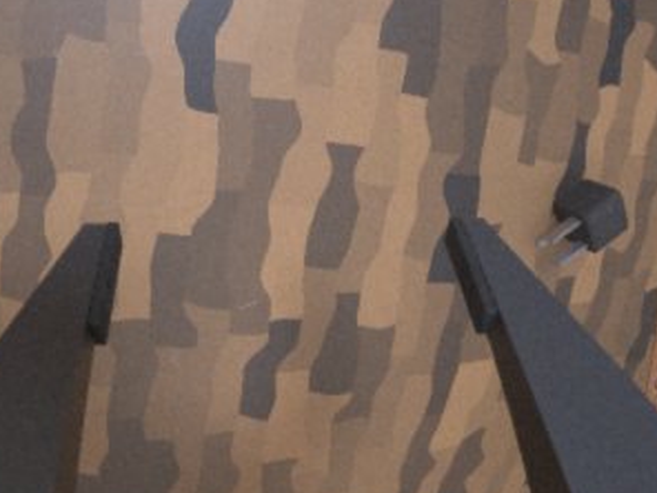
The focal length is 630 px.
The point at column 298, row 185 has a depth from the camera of 23.6 centimetres.
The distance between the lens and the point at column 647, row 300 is 32 centimetres.
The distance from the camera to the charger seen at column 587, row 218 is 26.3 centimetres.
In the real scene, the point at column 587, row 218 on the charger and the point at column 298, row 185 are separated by 12.9 centimetres, point to point.
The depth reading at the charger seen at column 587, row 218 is 26.3 centimetres.
